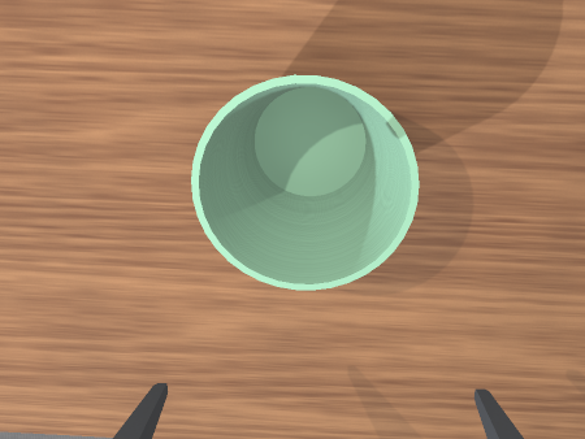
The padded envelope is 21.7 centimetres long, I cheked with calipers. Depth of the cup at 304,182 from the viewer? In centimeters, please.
29.5 centimetres.

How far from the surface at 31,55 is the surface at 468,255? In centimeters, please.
25.1 centimetres.

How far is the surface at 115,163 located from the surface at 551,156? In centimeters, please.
23 centimetres.

